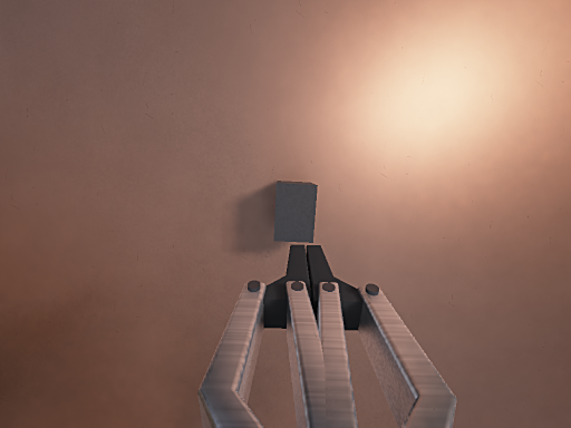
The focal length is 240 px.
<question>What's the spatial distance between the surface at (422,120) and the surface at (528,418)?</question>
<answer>41.6 cm</answer>
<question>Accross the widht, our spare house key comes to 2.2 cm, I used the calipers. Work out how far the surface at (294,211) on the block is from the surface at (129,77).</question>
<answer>20.9 cm</answer>
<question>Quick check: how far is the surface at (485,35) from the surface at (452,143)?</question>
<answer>10.4 cm</answer>
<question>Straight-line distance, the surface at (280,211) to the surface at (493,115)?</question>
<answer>24.3 cm</answer>
